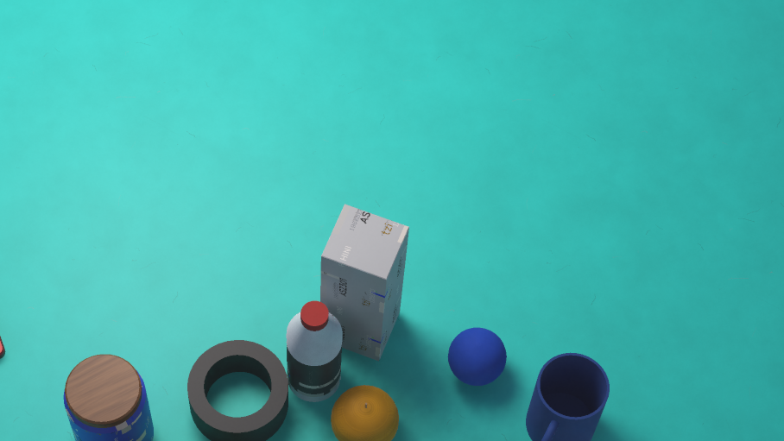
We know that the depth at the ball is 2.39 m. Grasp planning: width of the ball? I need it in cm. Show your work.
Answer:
Depth = 239.0 cm (as stated)
Edge pixels: (448, 356), (506, 356)
Size in pixels = 506 - 448 = 58 px
Focal length ~ 1780 px
Physical size = depth * size in pixels / focal length = 239.0 * 58 / 1780 = 7.8 cm
